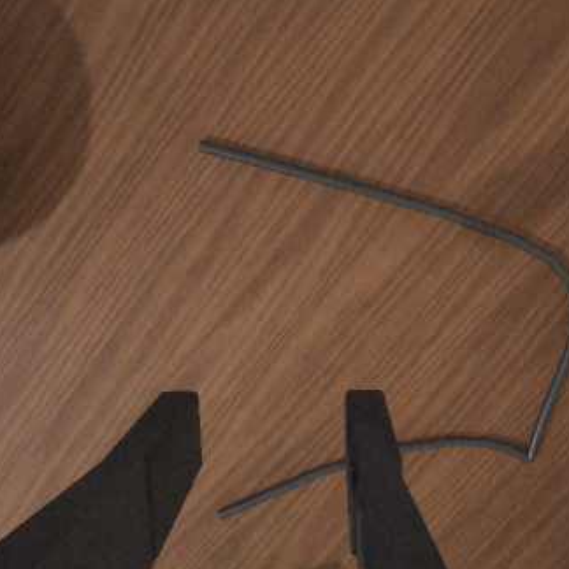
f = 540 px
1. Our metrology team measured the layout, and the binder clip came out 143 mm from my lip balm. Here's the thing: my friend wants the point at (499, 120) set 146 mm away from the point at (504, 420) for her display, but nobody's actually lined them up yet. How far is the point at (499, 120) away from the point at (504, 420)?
Straight line: 125 mm.
